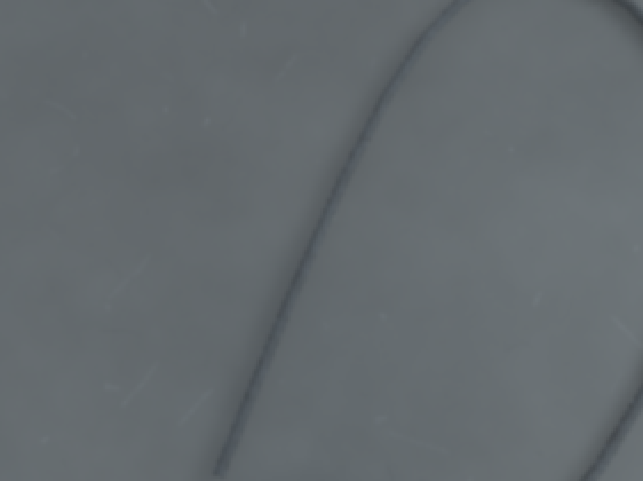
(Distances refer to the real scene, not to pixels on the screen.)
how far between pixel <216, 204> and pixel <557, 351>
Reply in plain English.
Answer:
The vector from pixel <216, 204> to pixel <557, 351> has a length of 4.9 inches.
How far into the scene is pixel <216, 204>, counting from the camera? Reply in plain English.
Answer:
Pixel <216, 204> sits 12.1 inches from the camera.
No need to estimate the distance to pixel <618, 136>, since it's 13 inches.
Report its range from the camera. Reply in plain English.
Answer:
The distance from the camera to pixel <618, 136> is 13 inches.
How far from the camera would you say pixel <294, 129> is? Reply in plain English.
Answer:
The camera is separated from pixel <294, 129> by 12.9 inches.
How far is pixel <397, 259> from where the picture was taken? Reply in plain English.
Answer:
The camera is separated from pixel <397, 259> by 12.3 inches.
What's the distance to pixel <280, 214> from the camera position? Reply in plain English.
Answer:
In camera coordinates, pixel <280, 214> has a depth of 12.5 inches.
